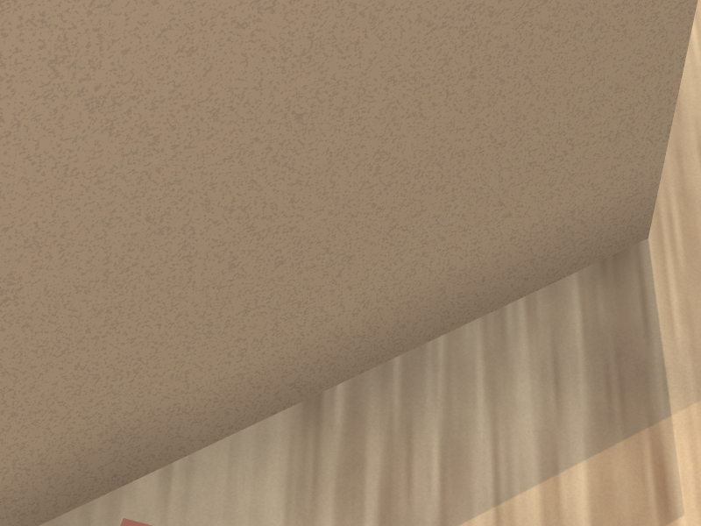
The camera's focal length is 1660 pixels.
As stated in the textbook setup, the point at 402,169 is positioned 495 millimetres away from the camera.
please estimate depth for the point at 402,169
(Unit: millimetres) 495 millimeters
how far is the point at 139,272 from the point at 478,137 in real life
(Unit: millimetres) 113 millimeters
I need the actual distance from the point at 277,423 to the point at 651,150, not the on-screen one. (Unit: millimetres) 155 millimeters
